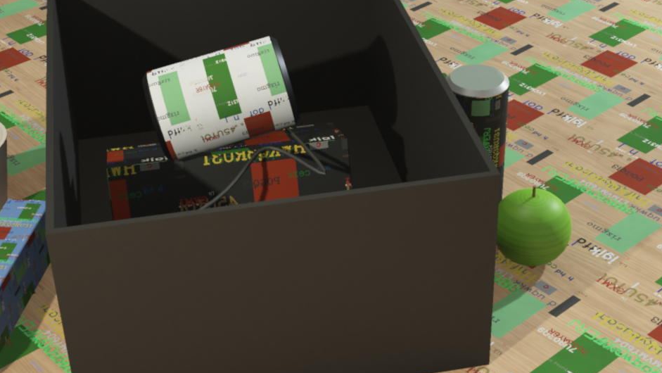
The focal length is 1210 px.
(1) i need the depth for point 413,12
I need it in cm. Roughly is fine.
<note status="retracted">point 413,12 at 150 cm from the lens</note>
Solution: I'd estimate 141 cm.
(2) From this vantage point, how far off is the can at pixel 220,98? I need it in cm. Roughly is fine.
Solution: The can at pixel 220,98 sits about 93 cm away.
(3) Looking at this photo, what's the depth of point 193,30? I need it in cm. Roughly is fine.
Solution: I'd say 115 cm.
